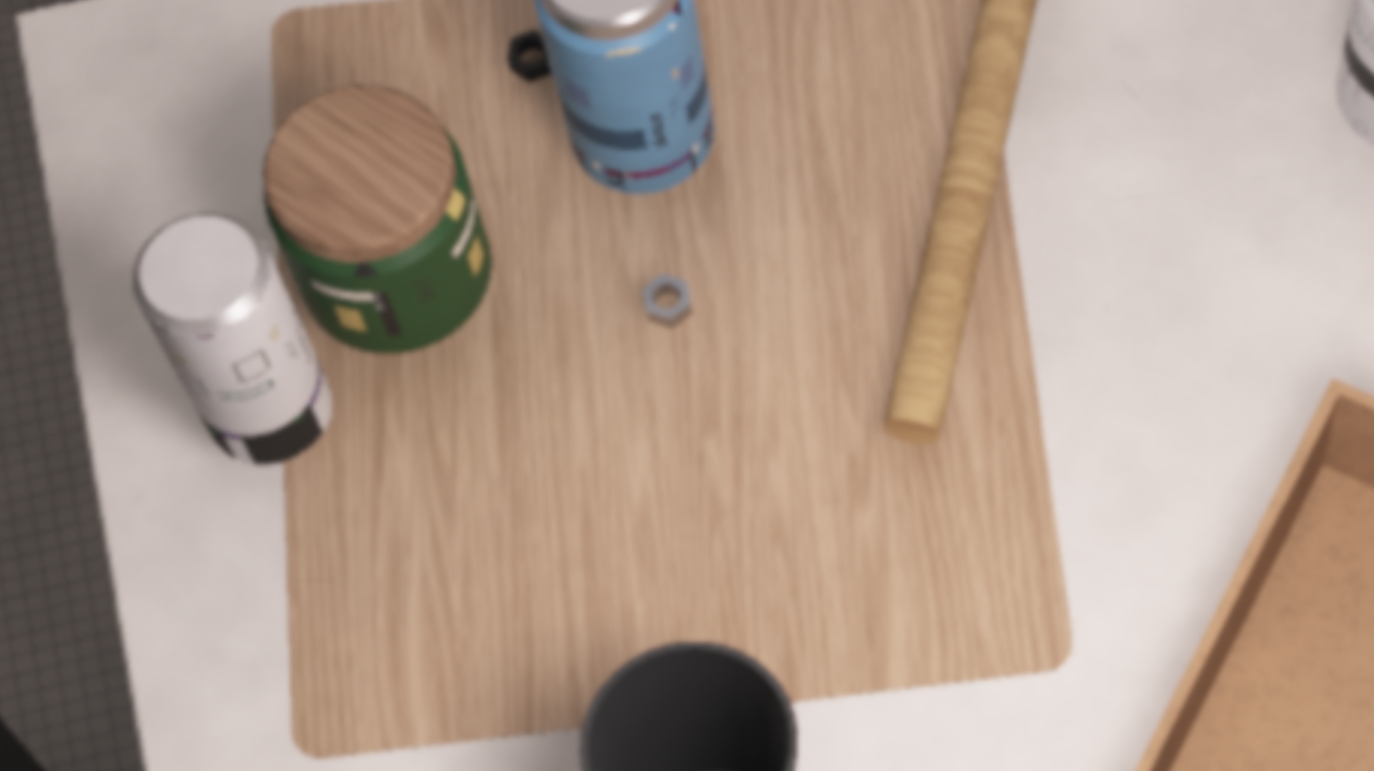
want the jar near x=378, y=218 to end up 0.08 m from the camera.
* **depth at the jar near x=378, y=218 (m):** 1.28
